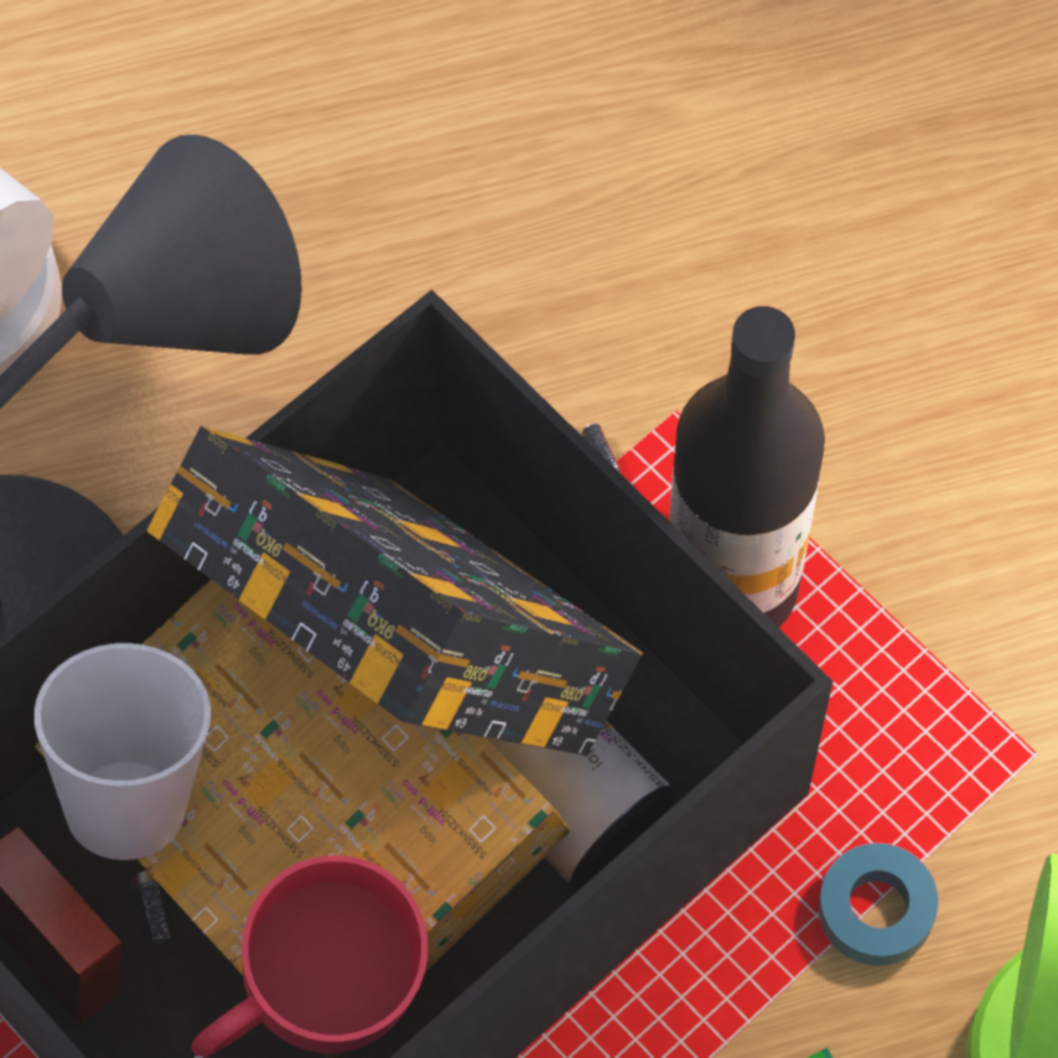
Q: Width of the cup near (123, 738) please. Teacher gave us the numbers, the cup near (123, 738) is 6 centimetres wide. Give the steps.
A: True size ~ 6.0 cm (your figure)
So the width is 6.0 cm.
